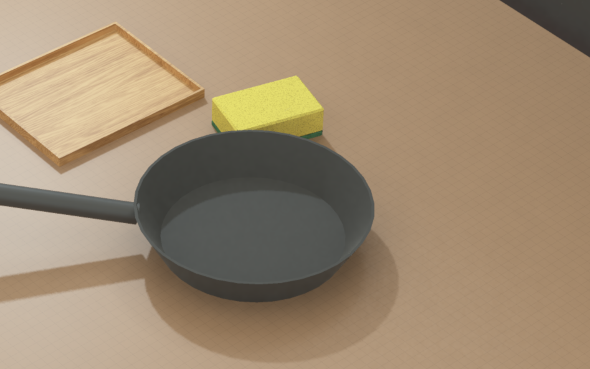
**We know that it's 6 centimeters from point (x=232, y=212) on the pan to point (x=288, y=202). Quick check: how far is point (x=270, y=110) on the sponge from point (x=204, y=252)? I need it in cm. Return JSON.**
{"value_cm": 21}

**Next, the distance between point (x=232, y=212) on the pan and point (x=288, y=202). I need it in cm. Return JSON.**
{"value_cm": 6}

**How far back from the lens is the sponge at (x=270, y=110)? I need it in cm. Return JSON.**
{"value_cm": 268}

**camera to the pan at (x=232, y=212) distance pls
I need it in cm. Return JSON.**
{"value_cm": 260}

